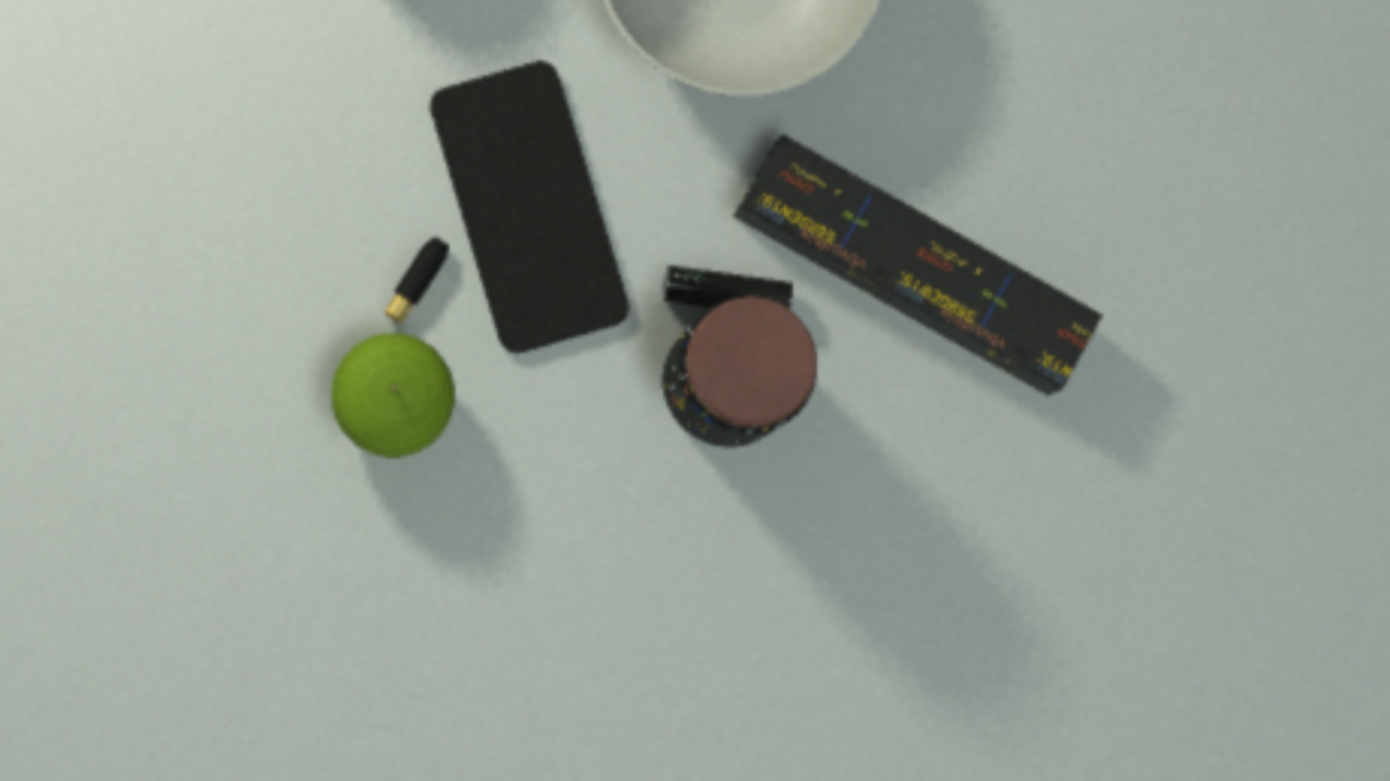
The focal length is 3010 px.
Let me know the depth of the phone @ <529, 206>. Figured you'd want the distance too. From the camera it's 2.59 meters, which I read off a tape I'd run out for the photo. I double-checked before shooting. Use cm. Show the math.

Distance from the camera = 259.0 cm (given)
Answer: 259.0 cm
